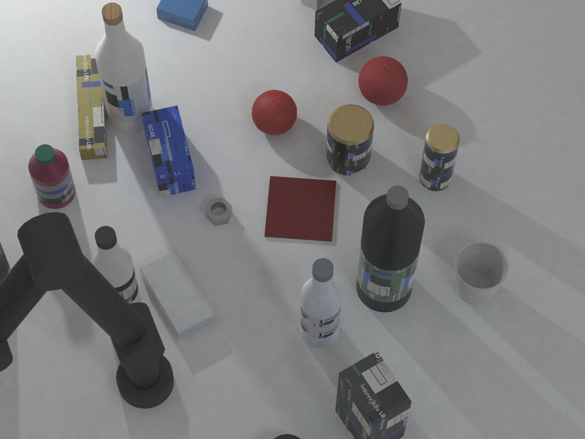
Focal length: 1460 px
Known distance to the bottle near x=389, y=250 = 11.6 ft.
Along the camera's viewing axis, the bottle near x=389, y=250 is 11.6 ft out.
